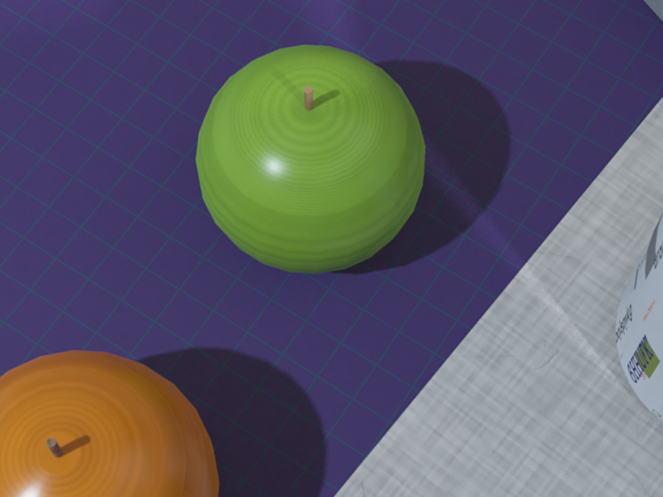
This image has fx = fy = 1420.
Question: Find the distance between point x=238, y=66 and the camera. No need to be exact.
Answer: 50 centimeters

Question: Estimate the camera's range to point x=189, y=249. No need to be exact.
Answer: 47 centimeters

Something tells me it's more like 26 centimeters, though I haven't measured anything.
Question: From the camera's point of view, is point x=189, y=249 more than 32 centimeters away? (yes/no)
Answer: Yes

